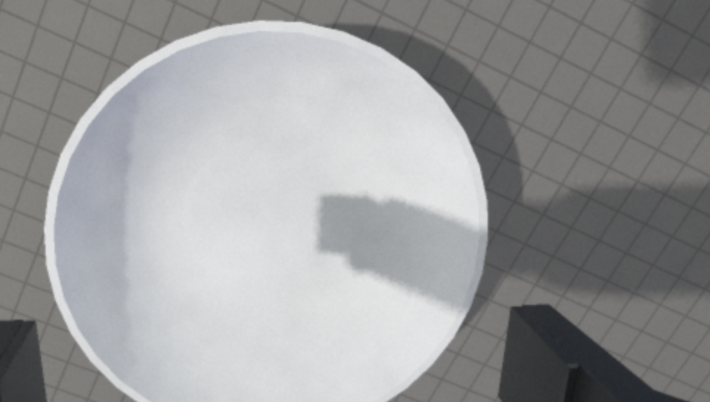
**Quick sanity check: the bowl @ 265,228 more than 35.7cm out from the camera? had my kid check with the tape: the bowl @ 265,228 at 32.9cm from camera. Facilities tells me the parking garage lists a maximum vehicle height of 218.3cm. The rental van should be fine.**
No

